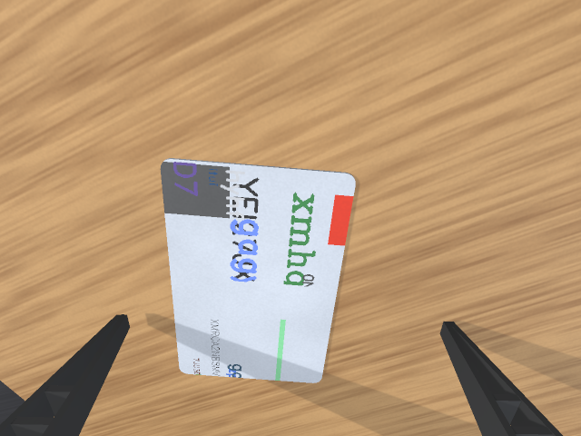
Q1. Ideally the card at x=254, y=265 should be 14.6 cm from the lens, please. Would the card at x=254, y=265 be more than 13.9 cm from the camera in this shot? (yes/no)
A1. No

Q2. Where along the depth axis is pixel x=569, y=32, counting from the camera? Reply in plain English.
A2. 8.5 cm.

